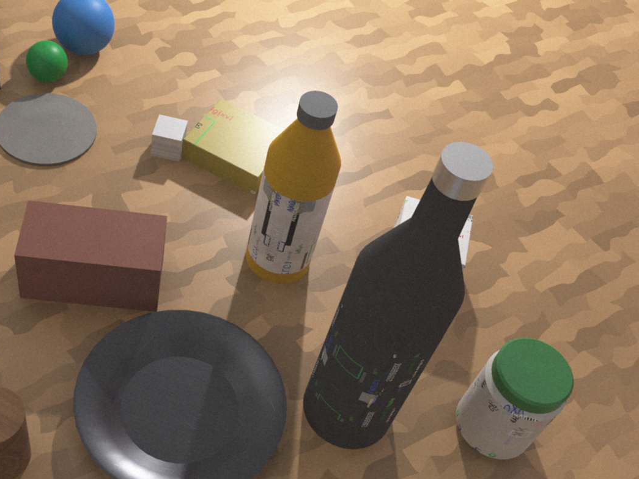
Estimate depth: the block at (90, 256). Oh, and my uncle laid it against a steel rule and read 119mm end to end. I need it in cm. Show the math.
Physical size ≈ 11.9 cm (your figure)
Edges: (16, 248), (162, 264)
Apparent size = √((162 - 16)² + (264 - 248)²) = 147 px
Focal length ≈ 860 px
Depth = focal length × physical size / apparent size = 860 × 11.9 / 147 = 69.6 cm
